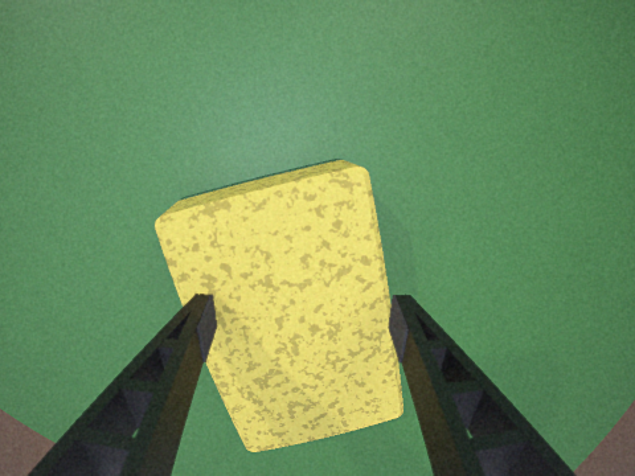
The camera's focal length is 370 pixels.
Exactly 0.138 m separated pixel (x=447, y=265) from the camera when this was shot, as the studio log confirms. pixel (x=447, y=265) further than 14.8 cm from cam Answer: No.
